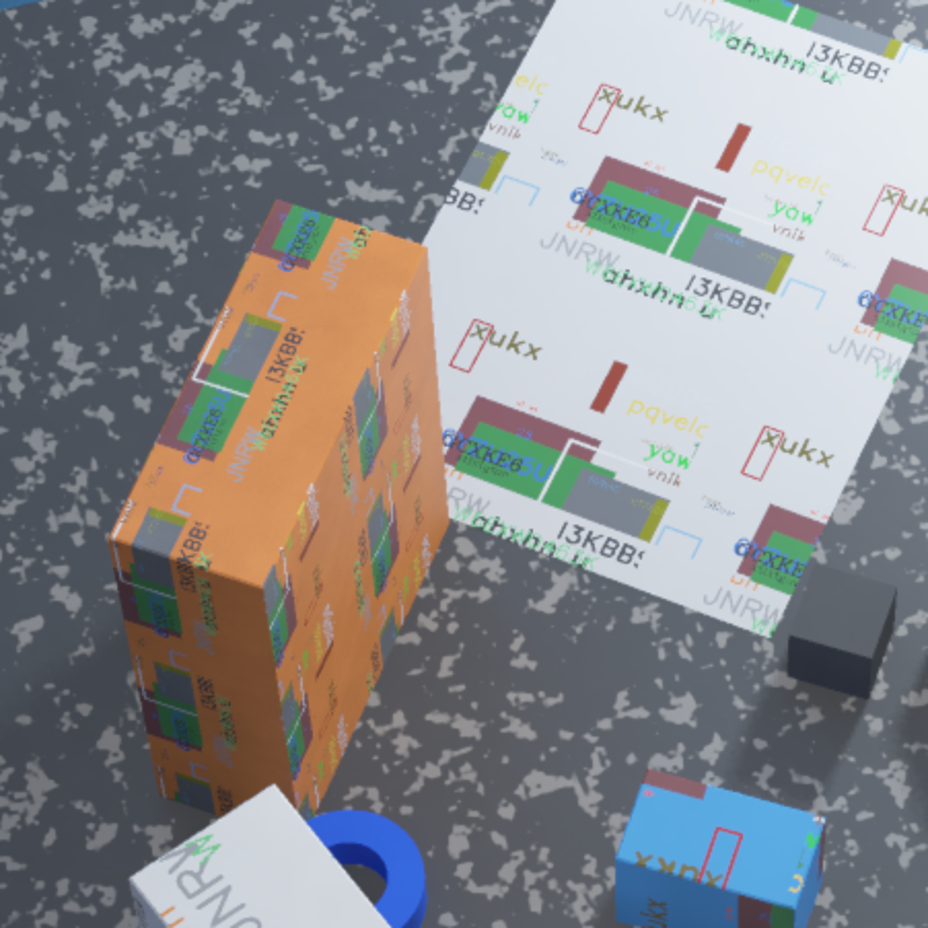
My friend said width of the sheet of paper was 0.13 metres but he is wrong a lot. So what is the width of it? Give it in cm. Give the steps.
Distance ≈ 202.5 cm
Edges: (466, 168), (895, 377)
Size in pixels = √((895 - 466)² + (377 - 168)²) = 477 px
Focal length ≈ 4800 px
Actual size = distance × size in pixels / focal length = 202.5 × 477 / 4800 = 20.1 cm
